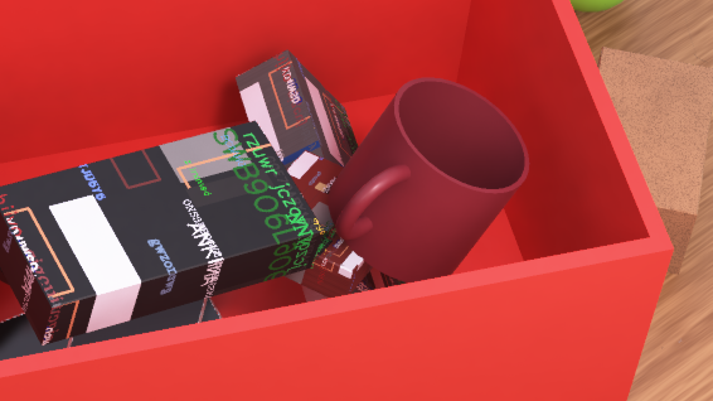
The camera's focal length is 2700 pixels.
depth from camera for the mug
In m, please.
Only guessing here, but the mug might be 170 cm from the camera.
1.52 m
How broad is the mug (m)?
0.09 m
